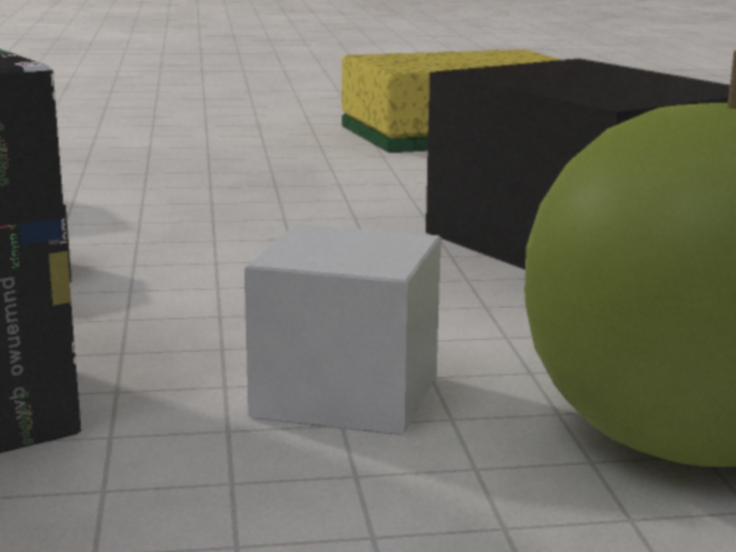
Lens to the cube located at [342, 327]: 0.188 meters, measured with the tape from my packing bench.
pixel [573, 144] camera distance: 0.255 meters
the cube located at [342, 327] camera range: 0.188 meters
